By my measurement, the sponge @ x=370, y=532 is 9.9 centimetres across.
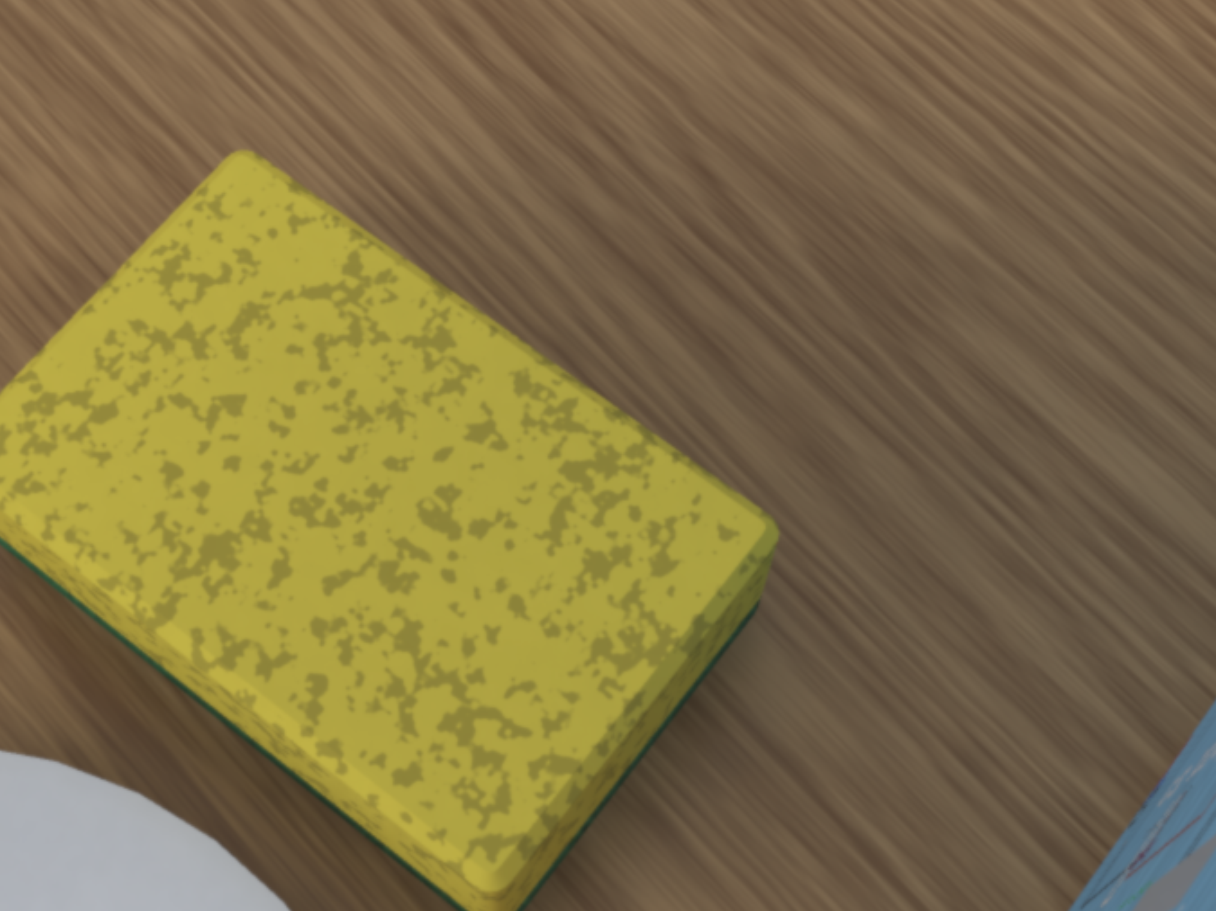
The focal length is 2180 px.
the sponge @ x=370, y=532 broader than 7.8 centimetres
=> Yep.
